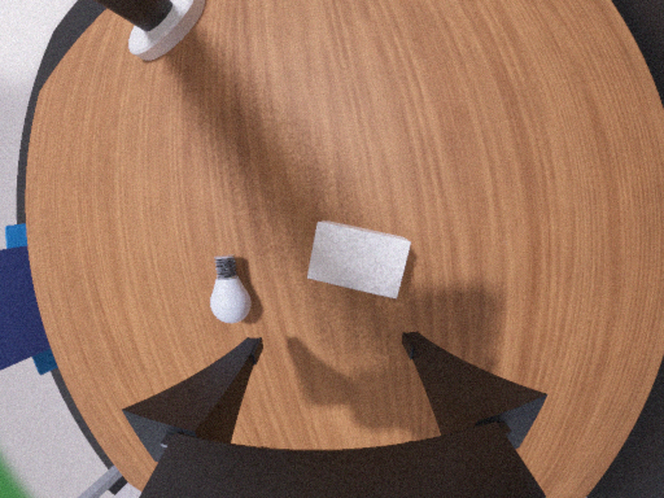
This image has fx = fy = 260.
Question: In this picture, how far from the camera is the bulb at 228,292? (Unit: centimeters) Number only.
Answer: 14.3

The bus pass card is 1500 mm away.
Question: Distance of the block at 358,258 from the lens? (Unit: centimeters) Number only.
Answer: 12

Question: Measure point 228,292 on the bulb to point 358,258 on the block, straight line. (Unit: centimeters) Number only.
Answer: 8

